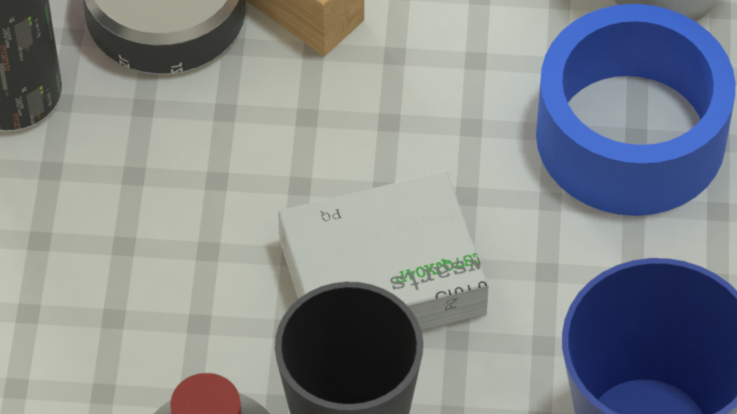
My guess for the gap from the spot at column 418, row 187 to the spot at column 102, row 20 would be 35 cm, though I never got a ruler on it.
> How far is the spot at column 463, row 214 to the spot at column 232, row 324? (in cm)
13
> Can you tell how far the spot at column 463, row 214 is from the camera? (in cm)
147
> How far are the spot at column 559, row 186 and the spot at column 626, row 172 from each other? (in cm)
5
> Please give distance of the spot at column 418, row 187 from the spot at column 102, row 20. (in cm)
19
